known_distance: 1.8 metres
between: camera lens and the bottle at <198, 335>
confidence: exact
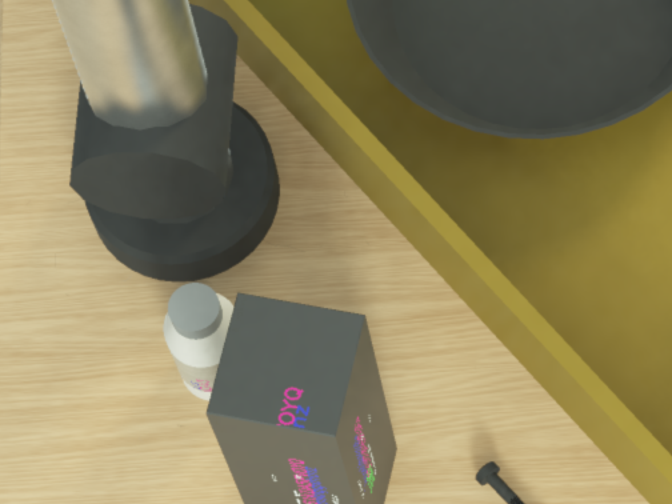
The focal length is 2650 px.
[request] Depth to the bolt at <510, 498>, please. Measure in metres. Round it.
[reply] 1.8 metres
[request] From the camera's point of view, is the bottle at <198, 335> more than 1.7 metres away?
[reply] yes
